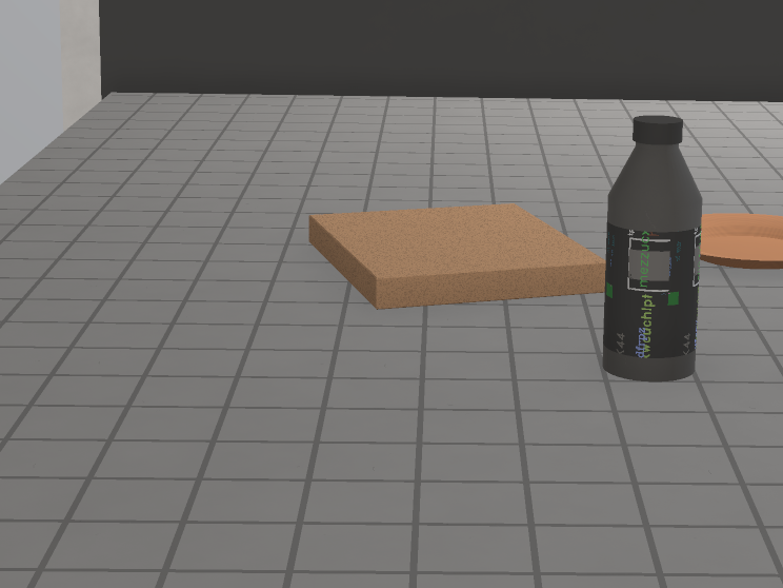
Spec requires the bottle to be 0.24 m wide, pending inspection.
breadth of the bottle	0.06 m.
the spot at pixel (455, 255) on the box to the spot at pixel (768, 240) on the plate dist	0.29 m.
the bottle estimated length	0.16 m.
